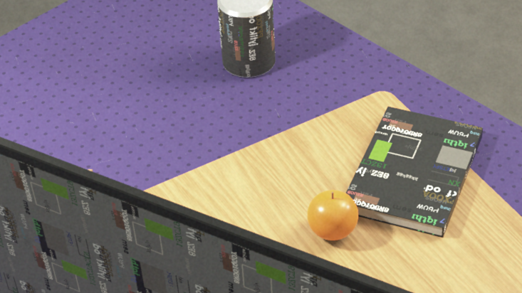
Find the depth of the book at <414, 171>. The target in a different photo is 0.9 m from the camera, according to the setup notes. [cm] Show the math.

Actual size ≈ 13.2 cm
Endpoints: (366, 151), (462, 188)
Apparent size = √((462 − 366)² + (188 − 151)²) = 103 px
Focal length ≈ 1150 px
Depth = focal length × actual size / apparent size = 1150 × 13.2 / 103 = 147.4 cm
